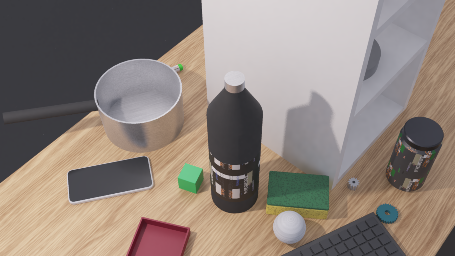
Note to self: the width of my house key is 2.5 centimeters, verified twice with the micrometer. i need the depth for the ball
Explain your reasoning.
Real size ≈ 5.5 cm
Edge pixels: (273, 227), (305, 227)
Size in pixels = 305 - 273 = 32 px
Focal length ≈ 560 px
Distance = focal length · real size / size in pixels = 560 · 5.5 / 32 = 96.2 cm
